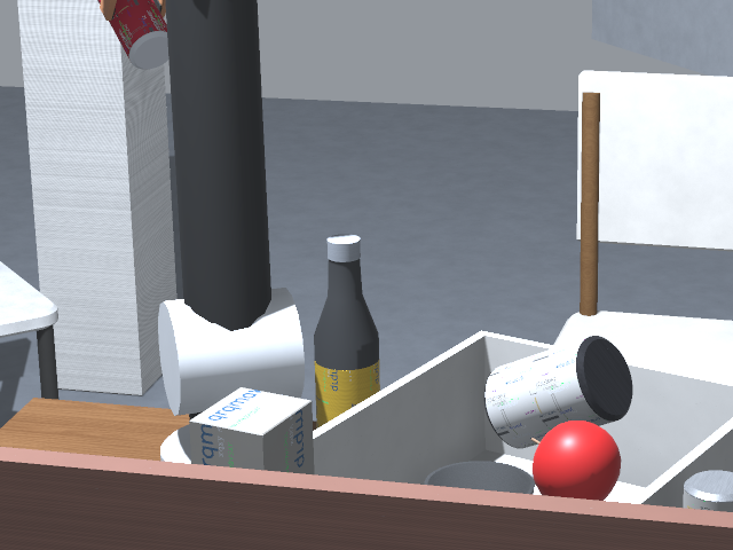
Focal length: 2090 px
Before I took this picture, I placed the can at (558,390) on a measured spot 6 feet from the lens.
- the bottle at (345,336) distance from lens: 7 feet
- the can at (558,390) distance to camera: 6 feet
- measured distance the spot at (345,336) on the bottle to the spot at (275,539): 2 feet
